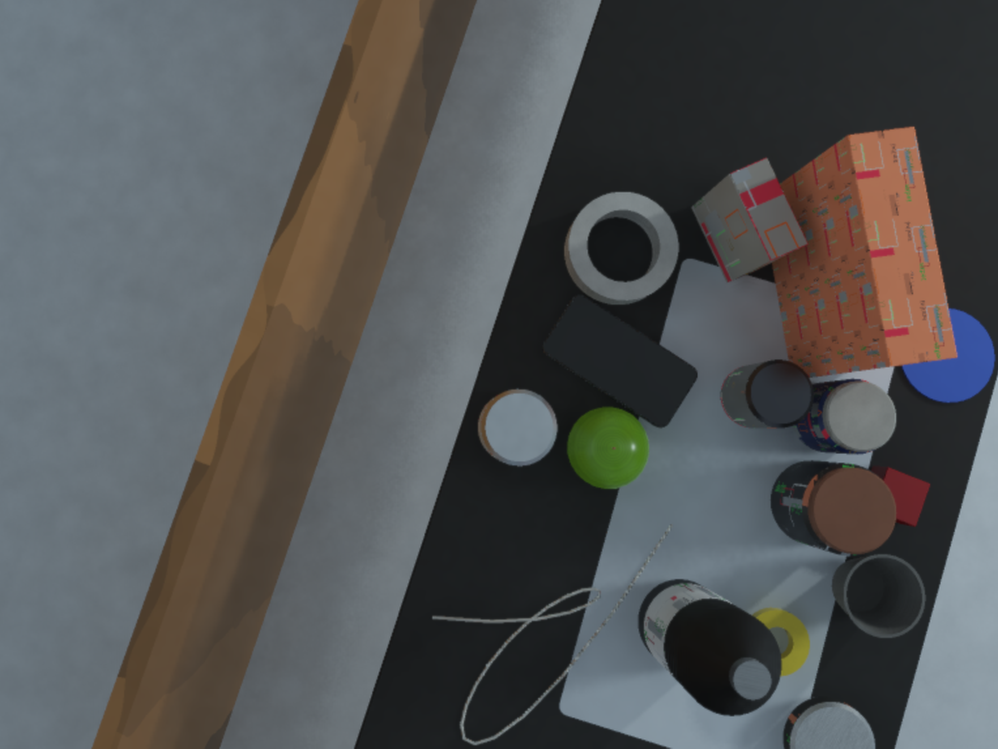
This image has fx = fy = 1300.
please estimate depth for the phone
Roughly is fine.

In camera coordinates, the phone has a depth of 1.4 m.

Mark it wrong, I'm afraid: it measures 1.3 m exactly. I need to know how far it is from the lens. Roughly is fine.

The depth of the phone is 1.3 m.

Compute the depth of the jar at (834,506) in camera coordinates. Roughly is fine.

Along the camera's viewing axis, the jar at (834,506) is 1.2 m out.

